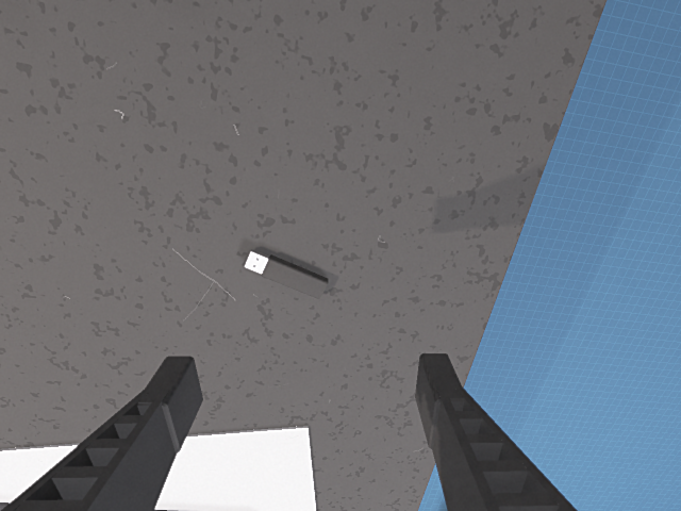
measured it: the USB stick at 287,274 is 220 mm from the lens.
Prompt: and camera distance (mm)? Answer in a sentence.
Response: The camera is 220 millimetres from the USB stick at 287,274.

